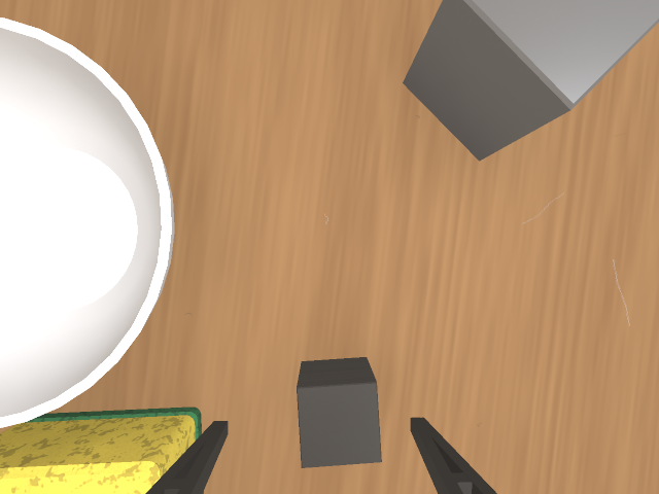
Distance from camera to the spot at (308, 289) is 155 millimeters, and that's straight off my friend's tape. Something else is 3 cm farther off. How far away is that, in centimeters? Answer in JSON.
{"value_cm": 18.5}

